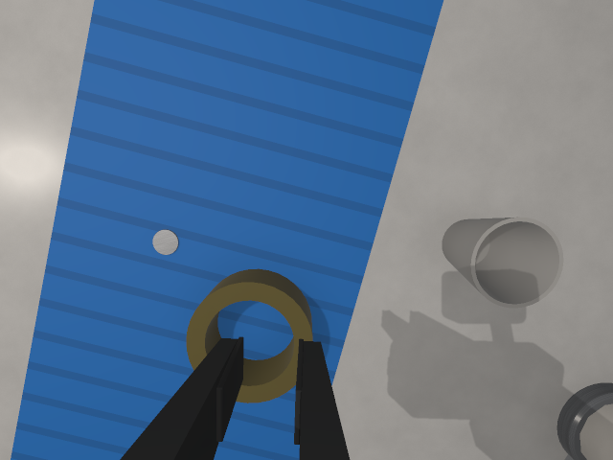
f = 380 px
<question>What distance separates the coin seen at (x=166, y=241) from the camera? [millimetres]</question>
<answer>Approx. 358 mm</answer>
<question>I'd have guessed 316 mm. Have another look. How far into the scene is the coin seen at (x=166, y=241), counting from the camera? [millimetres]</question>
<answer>Approx. 358 mm</answer>
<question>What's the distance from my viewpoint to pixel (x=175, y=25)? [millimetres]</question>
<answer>Approx. 336 mm</answer>
